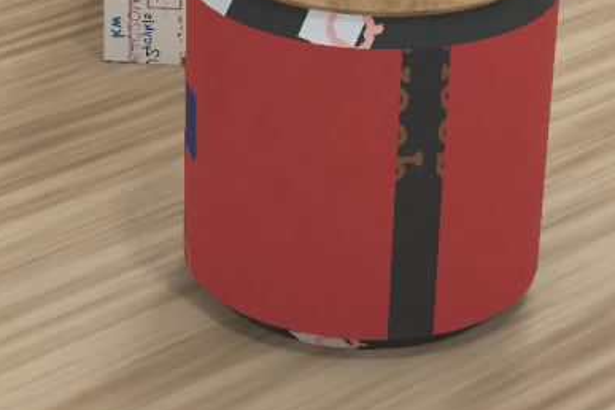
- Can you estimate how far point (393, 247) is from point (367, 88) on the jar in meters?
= 0.038
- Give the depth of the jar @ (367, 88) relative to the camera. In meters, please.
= 0.494
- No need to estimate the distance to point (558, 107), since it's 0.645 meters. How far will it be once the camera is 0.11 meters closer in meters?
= 0.535
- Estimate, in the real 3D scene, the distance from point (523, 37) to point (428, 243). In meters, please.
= 0.049
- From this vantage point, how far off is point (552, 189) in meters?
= 0.602
